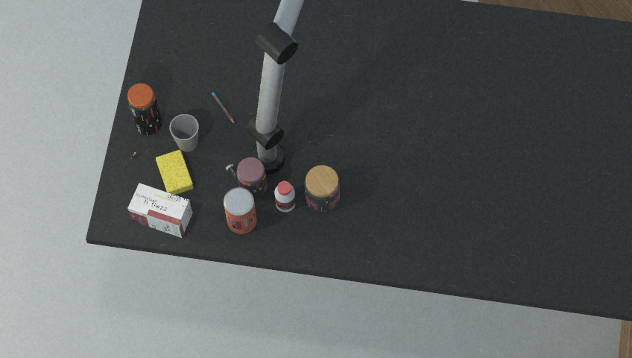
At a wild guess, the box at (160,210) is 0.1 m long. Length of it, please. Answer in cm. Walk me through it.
Depth: about 301.0 cm
Opposite edges: (131, 200), (188, 219)
Size in the image = sqrt((188 - 131)^2 + (219 - 200)^2) = 60 px
Focal length: about 1360 px
Physical size = depth * size in the image / focal length = 301.0 * 60 / 1360 = 13.3 cm
